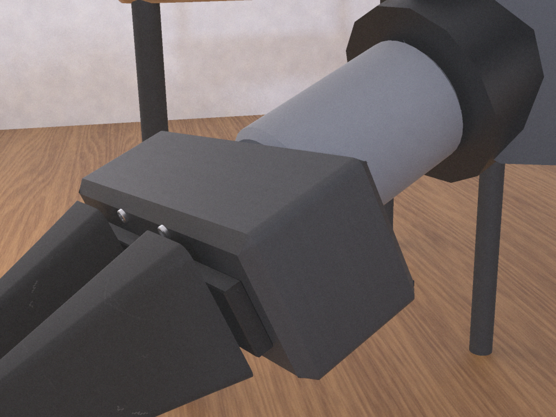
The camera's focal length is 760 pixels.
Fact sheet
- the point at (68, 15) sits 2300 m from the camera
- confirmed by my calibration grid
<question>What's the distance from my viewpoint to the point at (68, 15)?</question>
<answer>I think there's been a mix-up: it looks like 2293 mm, not 2300 m.</answer>
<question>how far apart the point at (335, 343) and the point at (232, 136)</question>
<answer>Roughly 1992 mm.</answer>
